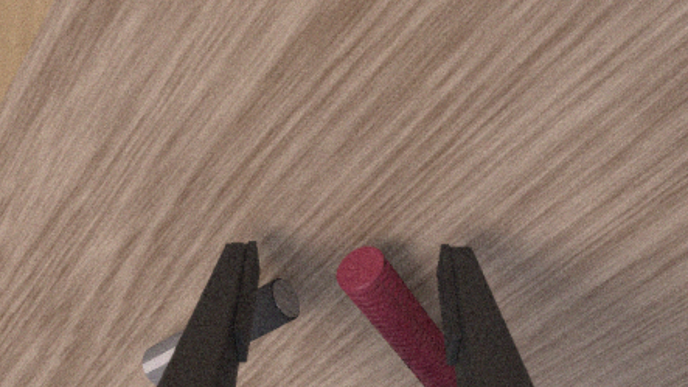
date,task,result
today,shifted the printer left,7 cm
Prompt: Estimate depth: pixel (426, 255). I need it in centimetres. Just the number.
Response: 15.3

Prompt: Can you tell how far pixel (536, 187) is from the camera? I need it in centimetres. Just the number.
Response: 13.9

